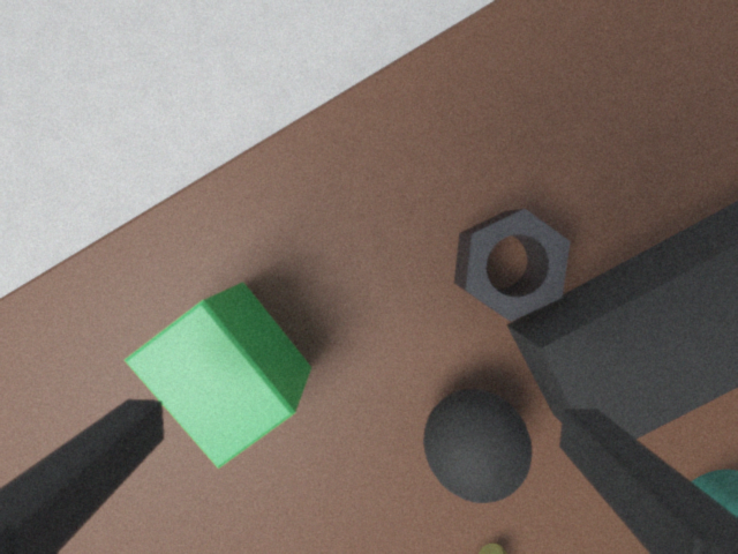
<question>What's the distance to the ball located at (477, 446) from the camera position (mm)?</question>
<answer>approx. 138 millimetres</answer>
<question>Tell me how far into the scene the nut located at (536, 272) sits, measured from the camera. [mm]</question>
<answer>approx. 159 millimetres</answer>
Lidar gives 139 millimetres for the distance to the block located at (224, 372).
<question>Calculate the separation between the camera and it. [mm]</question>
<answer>139 millimetres</answer>
